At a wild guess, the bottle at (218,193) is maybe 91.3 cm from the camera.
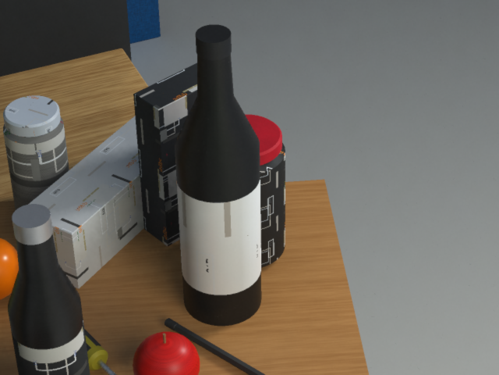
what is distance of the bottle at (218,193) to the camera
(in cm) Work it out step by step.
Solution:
True size ~ 7.5 cm
Edges: (176, 176), (259, 174)
Apparent size = sqrt((259 - 176)**2 + (176 - 174)**2) = 83 px
Focal length ~ 1330 px
Distance from the camera = focal length * true size / apparent size = 1330 * 7.5 / 83 = 120.2 cm
